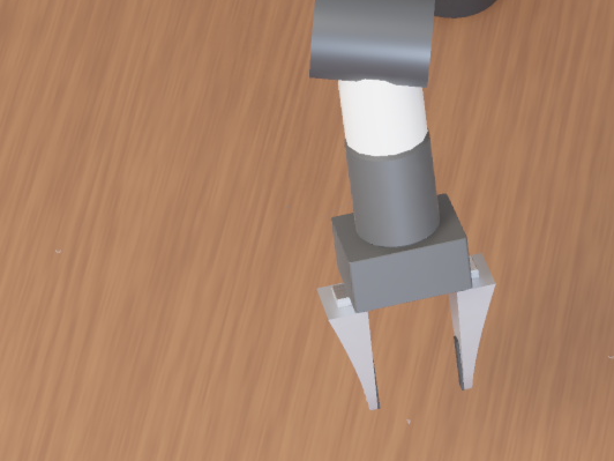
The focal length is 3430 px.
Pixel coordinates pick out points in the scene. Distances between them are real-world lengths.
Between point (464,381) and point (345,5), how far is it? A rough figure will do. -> 28 centimetres.
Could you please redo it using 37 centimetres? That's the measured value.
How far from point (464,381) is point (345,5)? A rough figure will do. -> 37 centimetres.
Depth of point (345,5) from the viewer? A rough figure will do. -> 253 centimetres.
